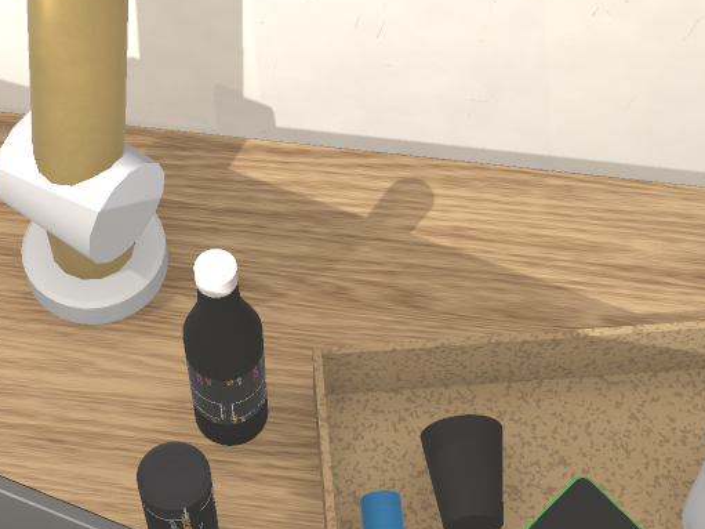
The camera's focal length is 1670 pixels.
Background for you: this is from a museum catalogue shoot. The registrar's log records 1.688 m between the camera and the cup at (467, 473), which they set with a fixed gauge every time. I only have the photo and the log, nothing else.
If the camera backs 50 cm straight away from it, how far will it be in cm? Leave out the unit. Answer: 218.8
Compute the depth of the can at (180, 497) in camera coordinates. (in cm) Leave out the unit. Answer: 156.8
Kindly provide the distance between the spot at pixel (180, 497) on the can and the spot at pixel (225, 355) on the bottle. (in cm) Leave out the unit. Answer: 14.7
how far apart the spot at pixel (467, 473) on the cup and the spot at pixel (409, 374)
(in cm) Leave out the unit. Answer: 15
